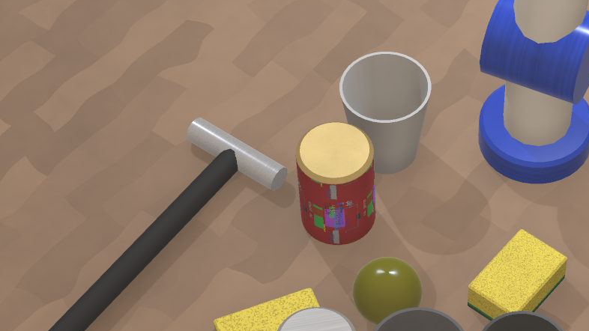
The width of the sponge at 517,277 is 0.2 feet.
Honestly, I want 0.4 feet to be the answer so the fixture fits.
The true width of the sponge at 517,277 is 0.2 feet.
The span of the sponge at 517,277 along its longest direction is 0.3 feet.
